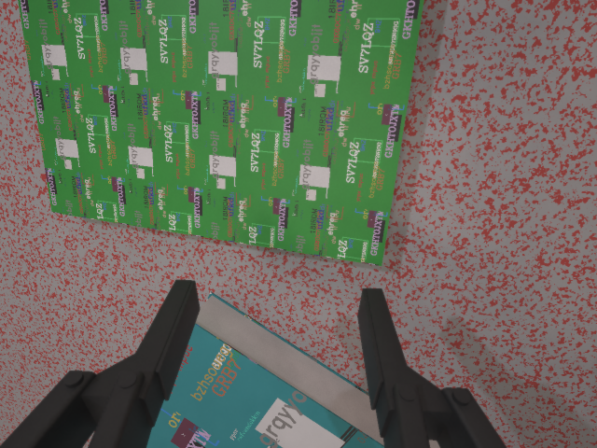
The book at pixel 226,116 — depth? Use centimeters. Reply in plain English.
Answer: Measured from the camera, the book at pixel 226,116 is 19.2 centimeters away.
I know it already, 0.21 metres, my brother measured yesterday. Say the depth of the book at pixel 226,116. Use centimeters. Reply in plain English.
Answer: The z-distance from the camera to the book at pixel 226,116 is 21 centimeters.
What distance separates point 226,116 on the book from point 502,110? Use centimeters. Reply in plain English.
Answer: A straight line from point 226,116 on the book to point 502,110 would be 15.8 centimeters long.
